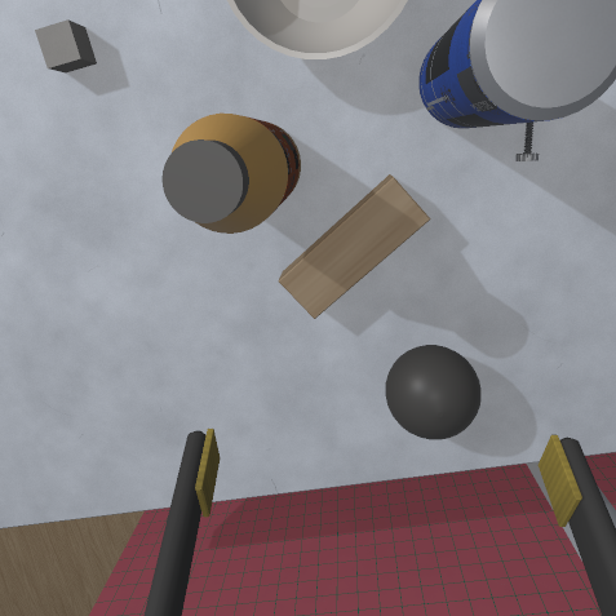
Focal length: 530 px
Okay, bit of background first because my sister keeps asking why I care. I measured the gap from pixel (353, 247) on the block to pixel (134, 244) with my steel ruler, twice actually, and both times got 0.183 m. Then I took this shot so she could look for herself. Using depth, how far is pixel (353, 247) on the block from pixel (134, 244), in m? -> 0.183 m
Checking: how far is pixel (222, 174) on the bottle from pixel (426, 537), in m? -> 0.655 m
